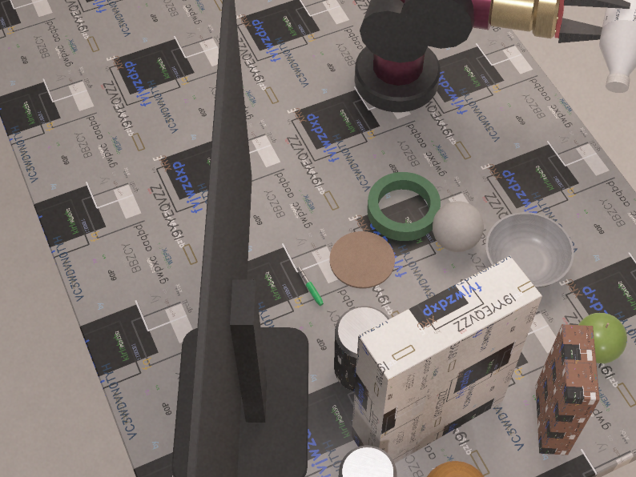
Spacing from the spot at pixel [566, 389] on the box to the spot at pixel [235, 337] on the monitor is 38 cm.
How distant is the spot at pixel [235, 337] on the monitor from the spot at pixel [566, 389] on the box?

38 cm

